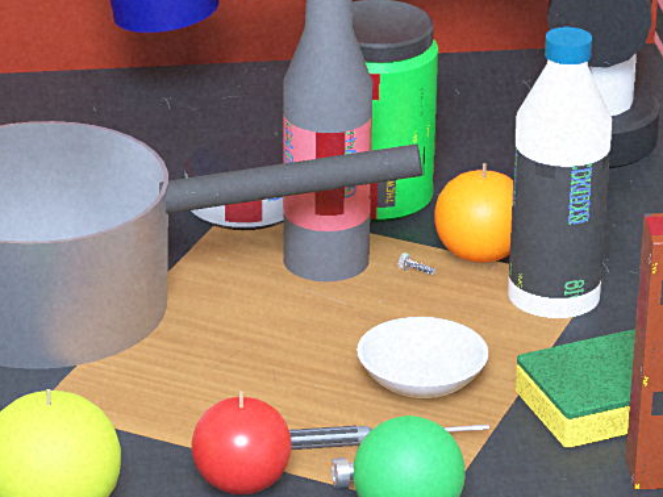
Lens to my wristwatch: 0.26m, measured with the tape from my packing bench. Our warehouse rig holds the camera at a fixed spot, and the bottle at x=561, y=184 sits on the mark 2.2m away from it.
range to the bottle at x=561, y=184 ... 2.2m
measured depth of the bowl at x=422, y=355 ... 2.2m
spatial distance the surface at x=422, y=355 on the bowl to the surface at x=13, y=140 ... 0.4m
